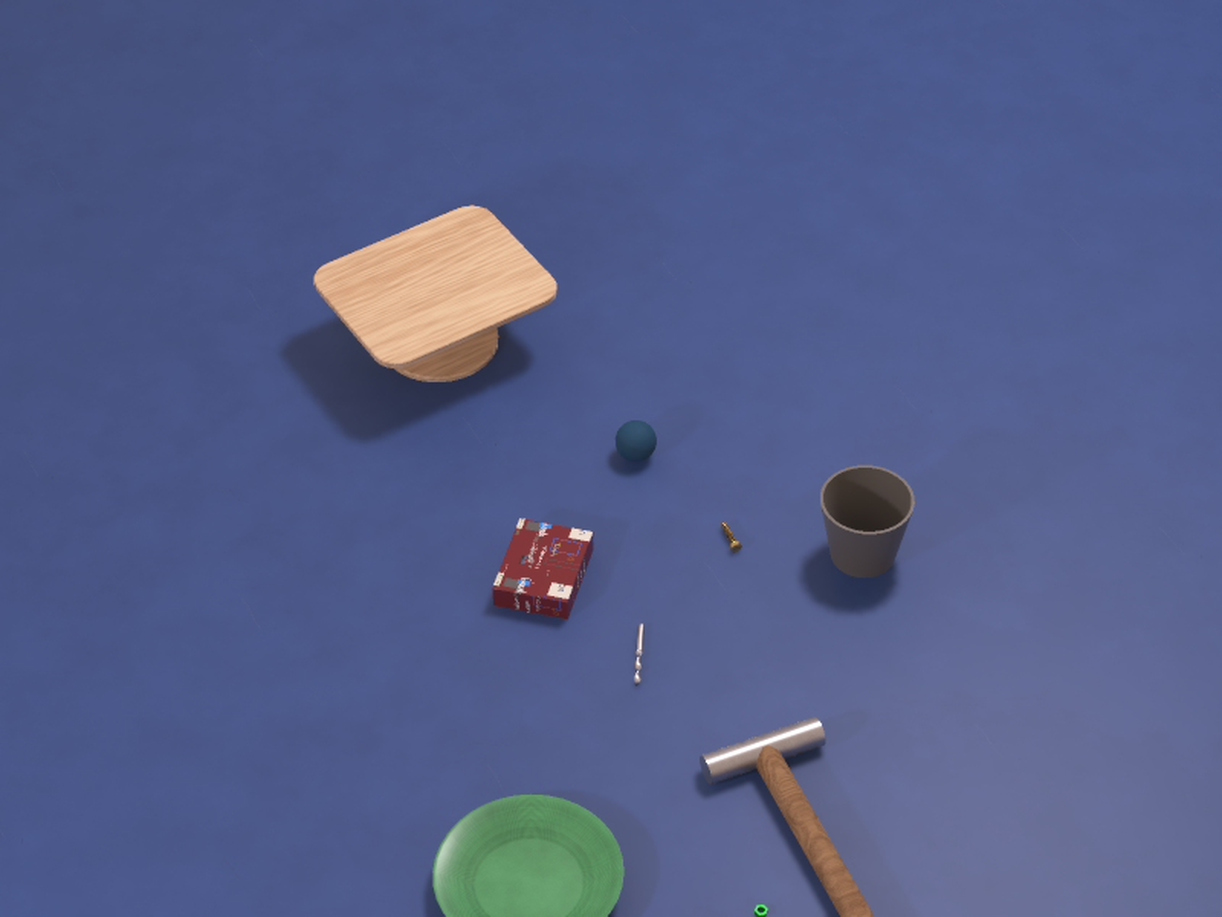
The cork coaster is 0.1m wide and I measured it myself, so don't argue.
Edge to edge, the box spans 0.08m.
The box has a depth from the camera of 2.41m.
